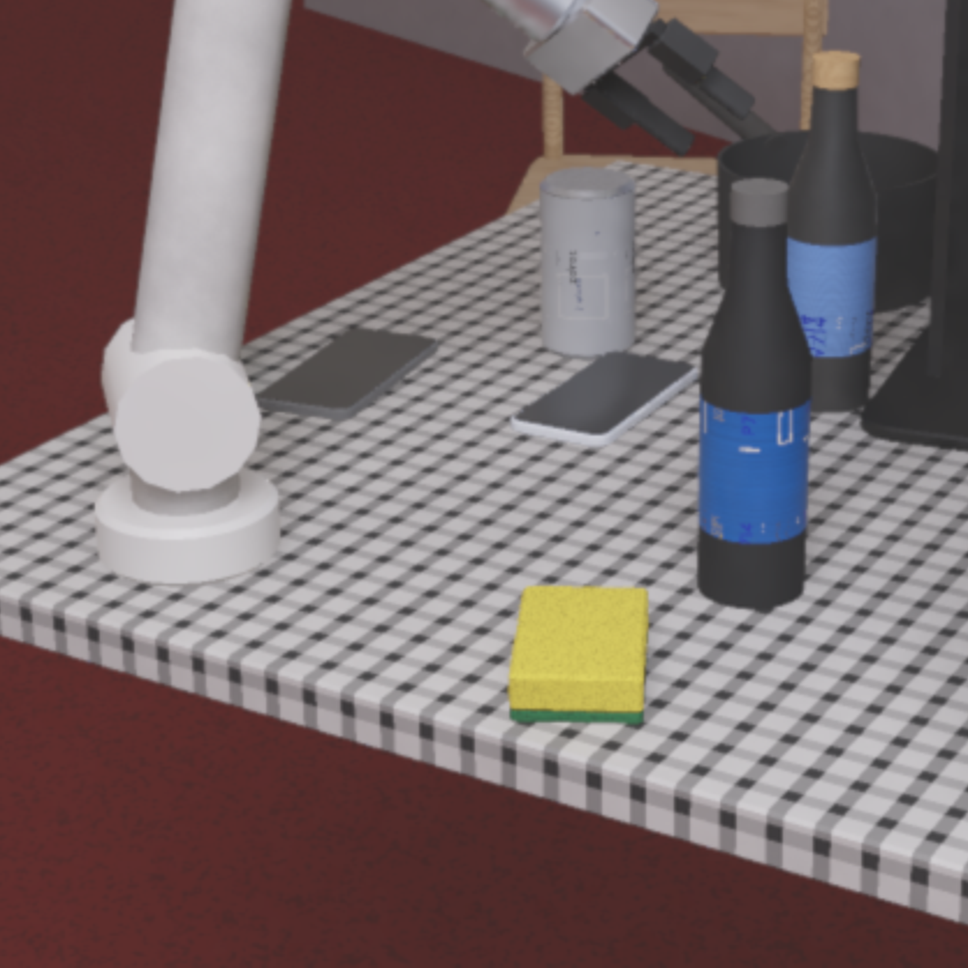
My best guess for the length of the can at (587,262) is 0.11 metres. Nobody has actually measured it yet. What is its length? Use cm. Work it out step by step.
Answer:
Depth: about 166.8 cm
Opposite edges: (587, 167), (587, 357)
Size in the image = 357 - 167 = 190 px
Focal length: about 2410 px
True size = depth * size in the image / focal length = 166.8 * 190 / 2410 = 13.2 cm
